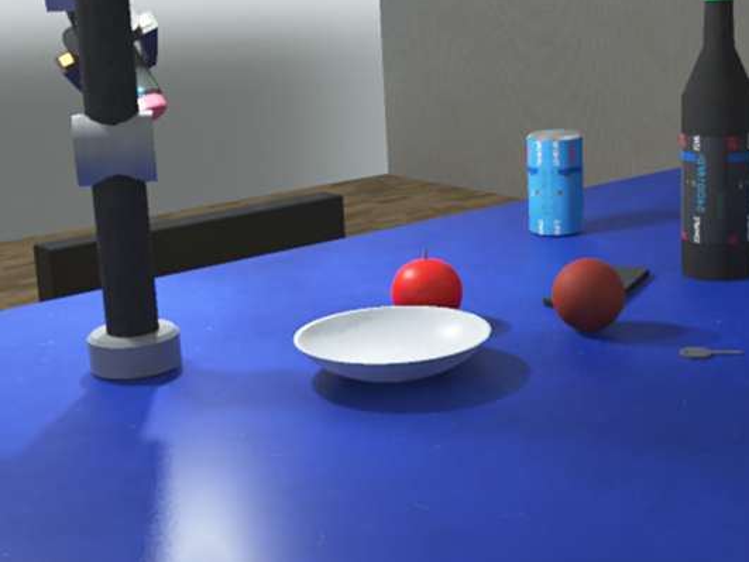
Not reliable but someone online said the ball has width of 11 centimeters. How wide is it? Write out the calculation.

Depth ≈ 121.1 cm
Edge pixels: (552, 295), (624, 295)
Apparent size = 624 − 552 = 72 px
Focal length ≈ 1350 px
Real size = depth × apparent size ÷ focal length = 121.1 × 72 ÷ 1350 = 6.5 cm
